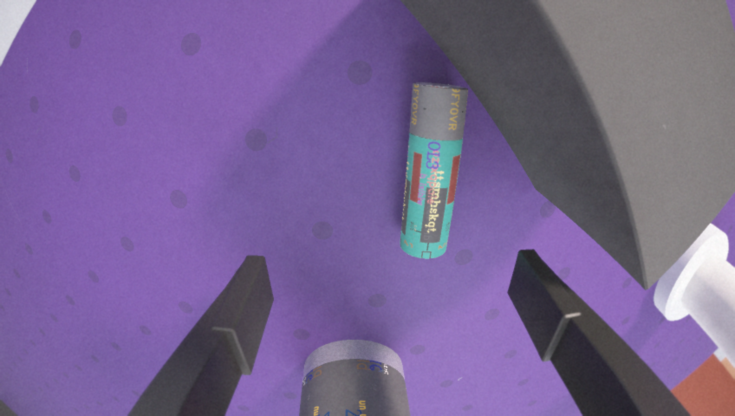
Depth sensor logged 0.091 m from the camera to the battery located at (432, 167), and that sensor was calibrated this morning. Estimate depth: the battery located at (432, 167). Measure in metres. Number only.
0.091
